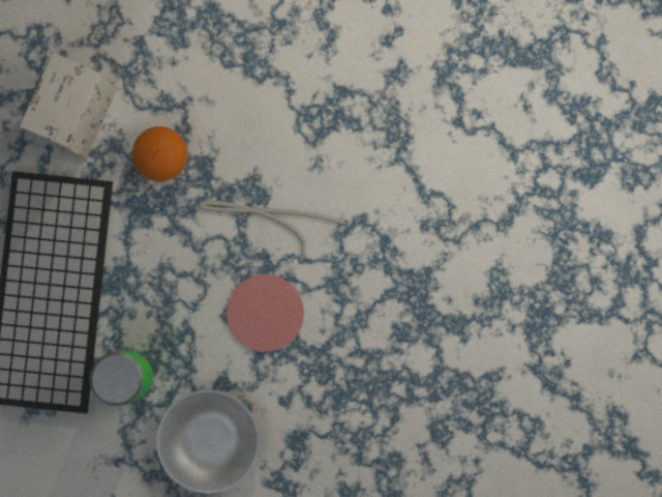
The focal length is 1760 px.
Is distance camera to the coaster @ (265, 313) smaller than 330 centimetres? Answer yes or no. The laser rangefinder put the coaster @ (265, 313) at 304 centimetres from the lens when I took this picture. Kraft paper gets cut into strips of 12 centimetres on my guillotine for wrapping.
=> yes
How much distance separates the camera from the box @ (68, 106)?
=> about 285 centimetres
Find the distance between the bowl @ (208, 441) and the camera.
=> about 303 centimetres
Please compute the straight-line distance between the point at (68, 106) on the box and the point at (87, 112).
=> about 5 centimetres
